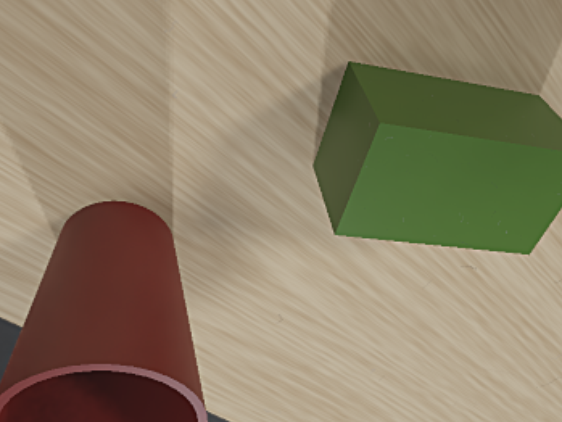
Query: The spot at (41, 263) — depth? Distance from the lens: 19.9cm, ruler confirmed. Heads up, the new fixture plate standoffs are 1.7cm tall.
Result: 19.9cm
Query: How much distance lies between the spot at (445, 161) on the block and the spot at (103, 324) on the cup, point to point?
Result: about 9.3cm
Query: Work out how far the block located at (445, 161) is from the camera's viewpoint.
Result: about 15.4cm
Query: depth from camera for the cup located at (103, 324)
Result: about 14.1cm
